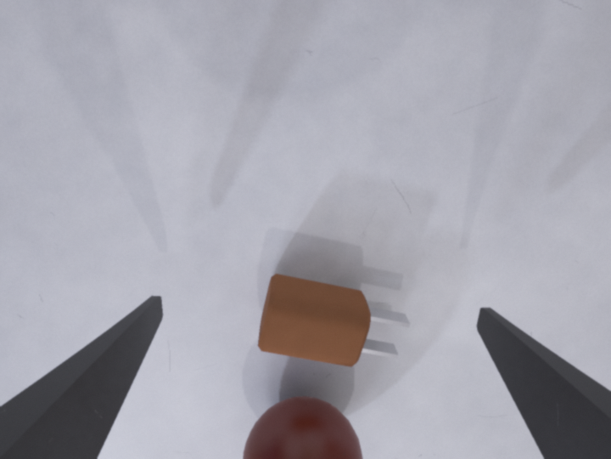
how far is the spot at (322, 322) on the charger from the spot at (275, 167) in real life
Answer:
approximately 2 in
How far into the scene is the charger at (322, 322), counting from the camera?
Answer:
approximately 4.8 in
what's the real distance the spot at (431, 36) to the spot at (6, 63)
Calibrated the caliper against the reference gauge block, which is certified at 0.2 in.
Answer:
approximately 4.8 in
